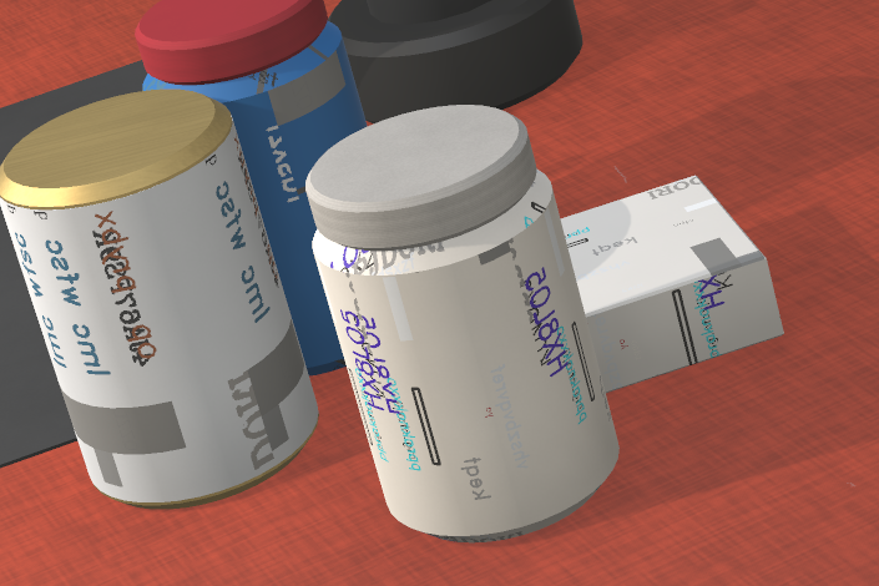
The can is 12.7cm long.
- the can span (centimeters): 12.7
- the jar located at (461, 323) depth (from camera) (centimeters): 90.2
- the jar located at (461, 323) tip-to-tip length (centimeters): 12.3
